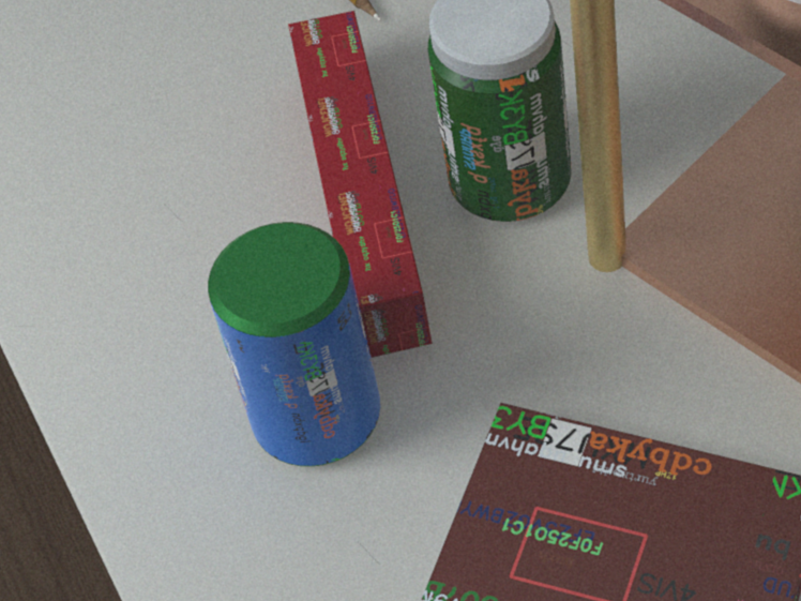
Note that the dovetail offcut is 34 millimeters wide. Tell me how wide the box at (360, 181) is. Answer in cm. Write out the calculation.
Distance from the camera ≈ 104.3 cm
Endpoints: (324, 192), (394, 175)
Size in pixels = √((394 - 324)² + (192 - 175)²) = 72 px
Focal length ≈ 1970 px
True size = distance from the camera · size in pixels / focal length = 104.3 · 72 / 1970 = 3.8 cm
